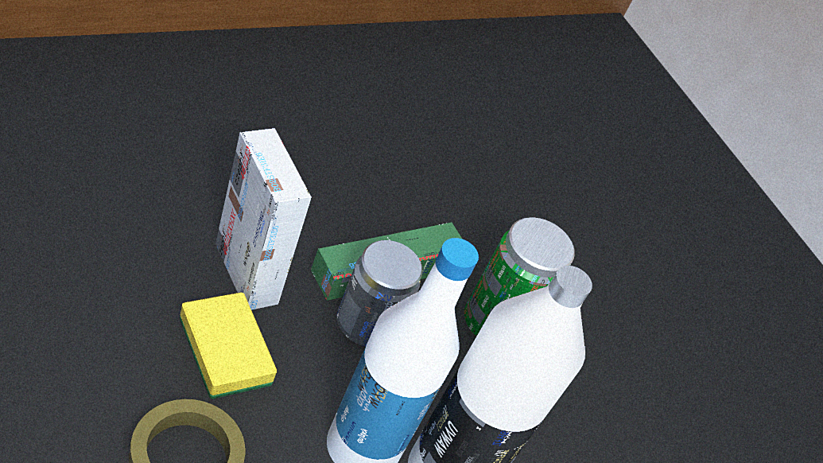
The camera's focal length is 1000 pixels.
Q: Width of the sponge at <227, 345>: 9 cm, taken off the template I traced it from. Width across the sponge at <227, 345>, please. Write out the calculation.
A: Actual span ~ 9.0 cm (as stated)
So the width is 9.0 cm.
